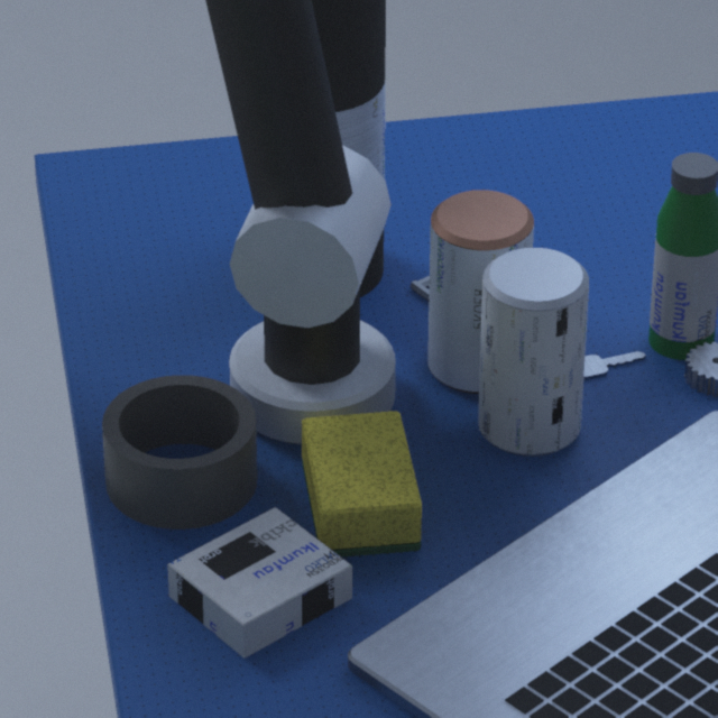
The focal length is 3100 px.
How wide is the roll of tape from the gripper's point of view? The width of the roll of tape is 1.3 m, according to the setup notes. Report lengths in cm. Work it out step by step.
1.3 m can't be right, so I'll go by the picture.
Distance ≈ 193.4 cm
Endpoints: (103, 452), (256, 452)
Span in the image = 256 - 103 = 153 px
True span = distance * span in the image / focal length = 193.4 * 153 / 3100 = 9.5 cm
